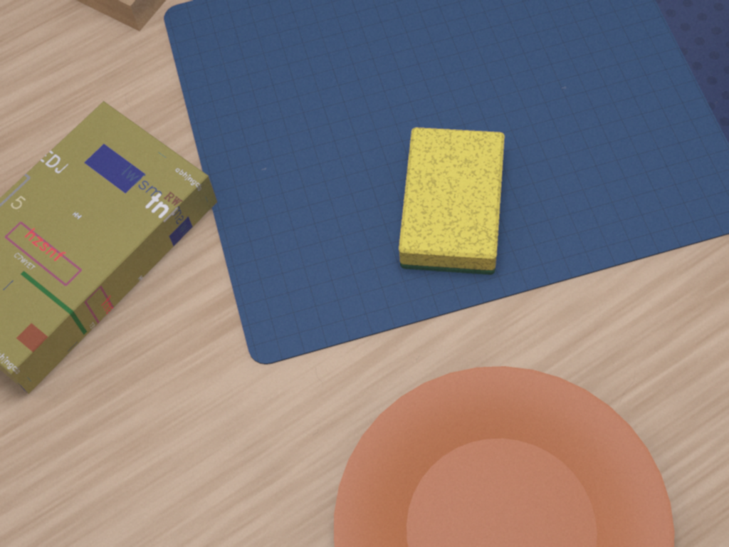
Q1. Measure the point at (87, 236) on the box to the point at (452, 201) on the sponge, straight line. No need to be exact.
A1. 24 centimeters

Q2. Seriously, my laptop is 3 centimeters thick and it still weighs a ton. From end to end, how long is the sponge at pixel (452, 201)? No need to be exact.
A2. 10 centimeters

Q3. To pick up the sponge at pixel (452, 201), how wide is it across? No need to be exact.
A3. 6 centimeters

